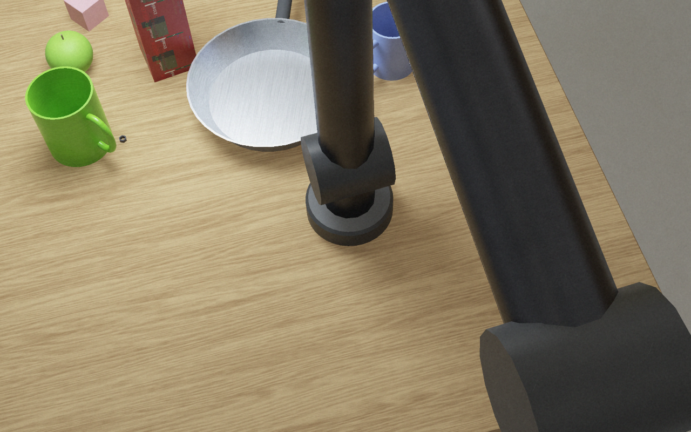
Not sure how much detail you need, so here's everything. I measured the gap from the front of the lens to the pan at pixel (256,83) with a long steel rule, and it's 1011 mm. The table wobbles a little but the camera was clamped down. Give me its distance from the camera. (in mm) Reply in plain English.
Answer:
The camera is separated from the pan at pixel (256,83) by 1011 mm.
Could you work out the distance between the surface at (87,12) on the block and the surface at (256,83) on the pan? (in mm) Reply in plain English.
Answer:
From the surface at (87,12) on the block to the surface at (256,83) on the pan it is 209 mm.
